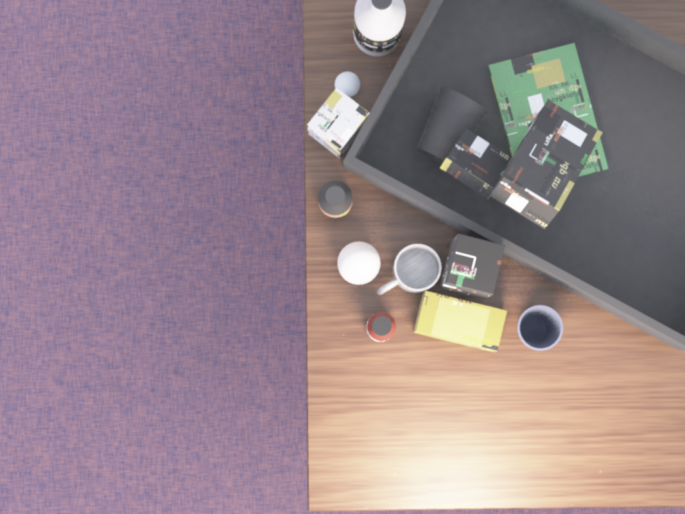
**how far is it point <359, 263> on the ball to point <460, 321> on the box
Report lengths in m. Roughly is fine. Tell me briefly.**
Close to 0.2 metres.

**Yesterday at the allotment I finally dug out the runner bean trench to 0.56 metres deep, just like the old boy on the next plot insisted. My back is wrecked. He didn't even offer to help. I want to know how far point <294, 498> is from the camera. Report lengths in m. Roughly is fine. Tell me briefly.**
3.9 metres, roughly.

